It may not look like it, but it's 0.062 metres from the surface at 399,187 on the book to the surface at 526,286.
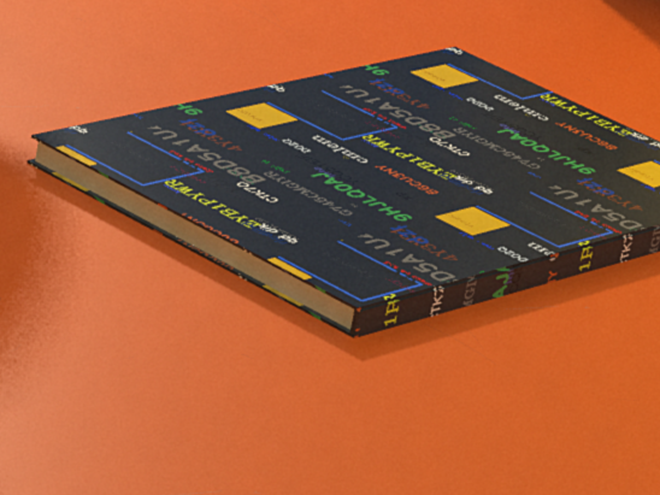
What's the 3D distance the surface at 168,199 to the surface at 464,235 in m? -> 0.095
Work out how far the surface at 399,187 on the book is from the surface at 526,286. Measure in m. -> 0.062
